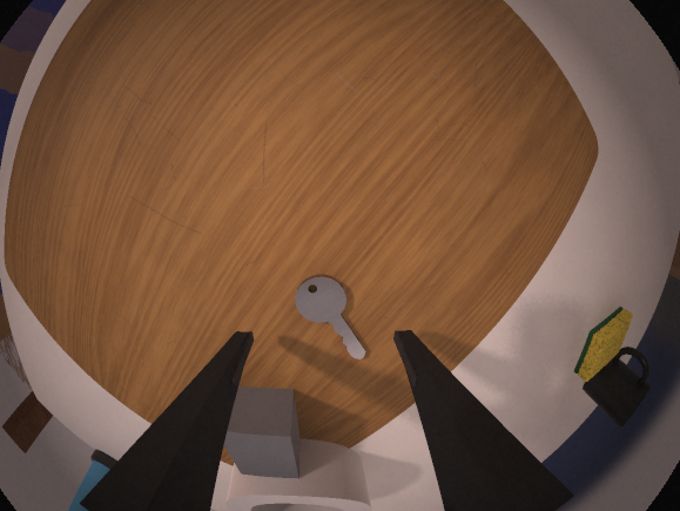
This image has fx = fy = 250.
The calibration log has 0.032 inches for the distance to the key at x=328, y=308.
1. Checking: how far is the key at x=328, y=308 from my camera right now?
Roughly 4.4 inches. The 0.032 inches figure must have the wrong number or unit.
